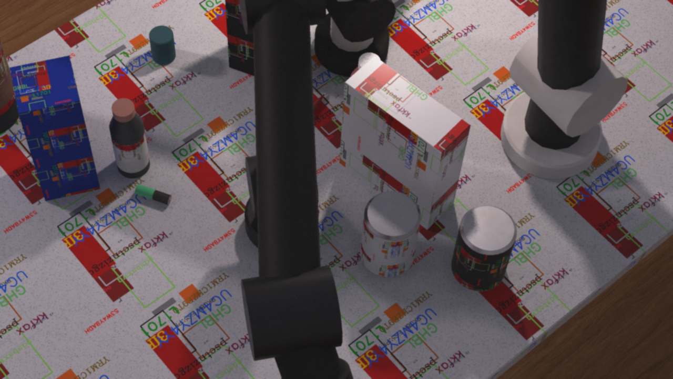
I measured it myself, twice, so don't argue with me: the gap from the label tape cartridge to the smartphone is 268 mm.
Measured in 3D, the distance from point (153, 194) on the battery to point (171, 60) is 238 mm.
